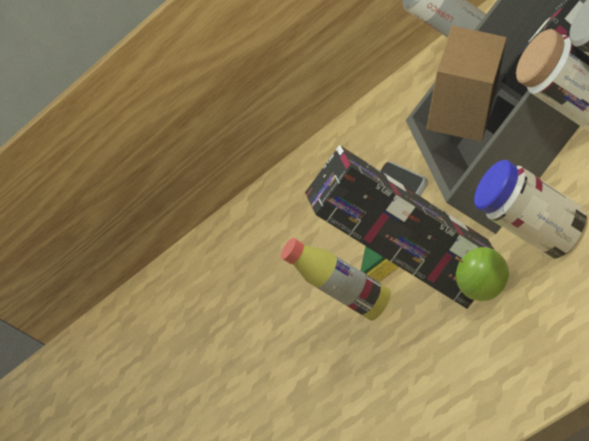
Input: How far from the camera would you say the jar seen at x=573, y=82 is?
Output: 314 centimeters
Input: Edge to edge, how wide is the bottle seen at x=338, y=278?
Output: 5 centimeters
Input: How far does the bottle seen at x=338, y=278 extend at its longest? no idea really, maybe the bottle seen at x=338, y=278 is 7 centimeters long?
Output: 15 centimeters
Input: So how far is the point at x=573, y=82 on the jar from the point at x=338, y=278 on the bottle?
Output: 44 centimeters
